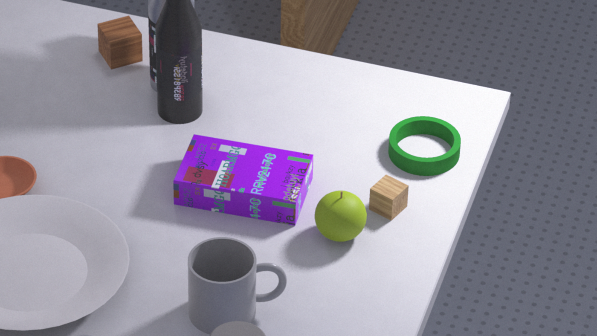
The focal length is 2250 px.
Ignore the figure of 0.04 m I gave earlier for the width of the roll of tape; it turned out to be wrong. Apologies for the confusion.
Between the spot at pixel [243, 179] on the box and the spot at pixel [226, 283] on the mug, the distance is 0.24 m.
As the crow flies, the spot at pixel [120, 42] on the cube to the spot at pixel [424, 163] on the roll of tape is 0.46 m.
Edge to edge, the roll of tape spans 0.09 m.
